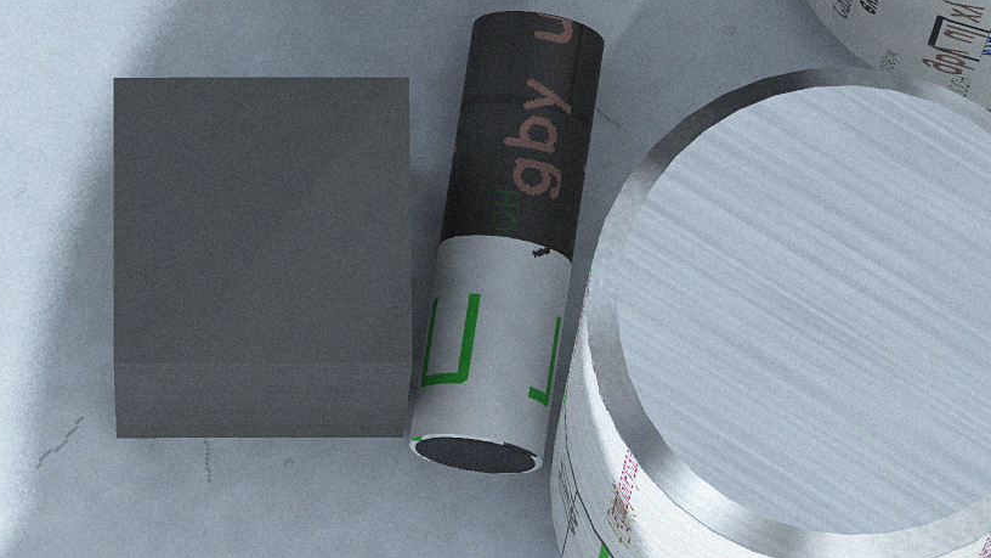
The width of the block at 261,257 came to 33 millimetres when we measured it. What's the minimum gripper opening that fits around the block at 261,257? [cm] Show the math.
True size ~ 3.3 cm, as given
There's nothing to calculate: the width is 3.3 cm.
